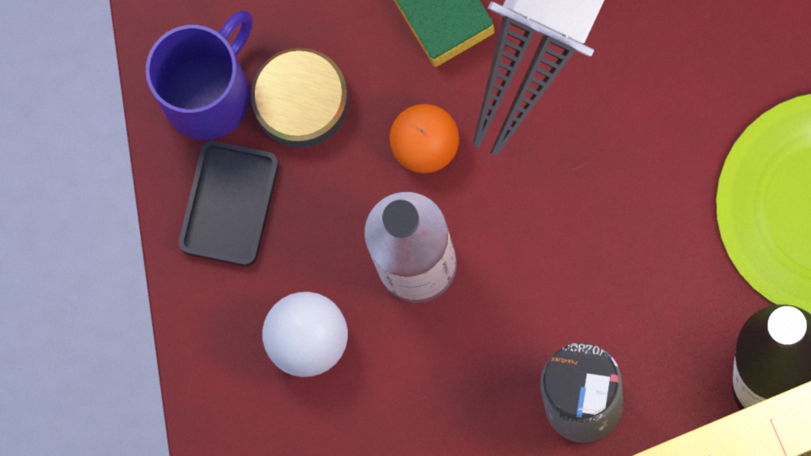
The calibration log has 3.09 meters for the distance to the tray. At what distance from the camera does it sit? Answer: 3.09 meters.
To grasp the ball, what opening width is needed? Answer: 0.07 meters.
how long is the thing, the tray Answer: 0.1 meters.
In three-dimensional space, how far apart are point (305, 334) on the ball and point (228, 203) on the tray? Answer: 0.17 meters.
